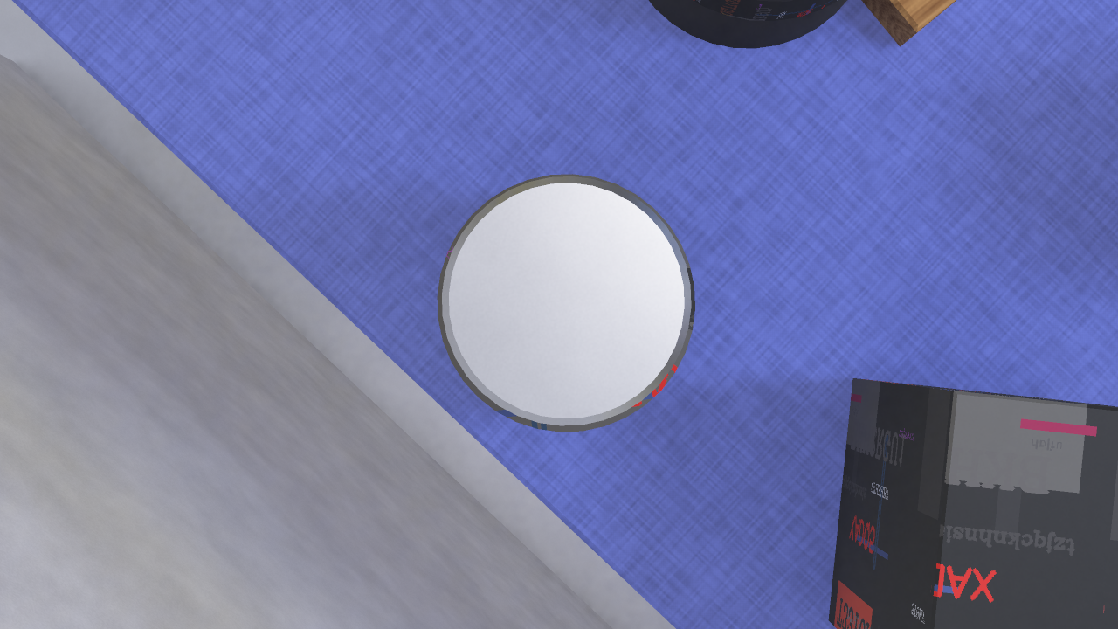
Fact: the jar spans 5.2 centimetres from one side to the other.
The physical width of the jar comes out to 5.2 centimetres.
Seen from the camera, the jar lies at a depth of 26.9 centimetres.
